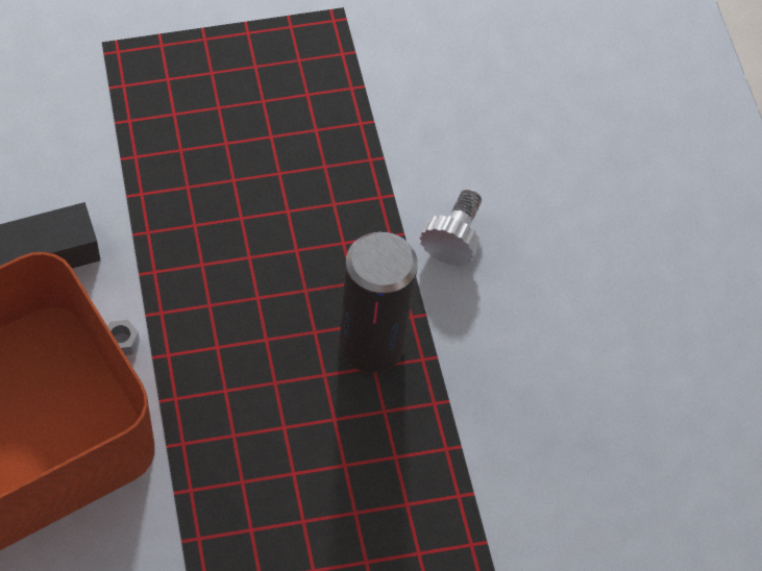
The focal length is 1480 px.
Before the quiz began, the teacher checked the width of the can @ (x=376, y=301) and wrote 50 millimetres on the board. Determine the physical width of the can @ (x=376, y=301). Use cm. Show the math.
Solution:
Physical size = 5.0 cm (from the question)
So the width is 5.0 cm.
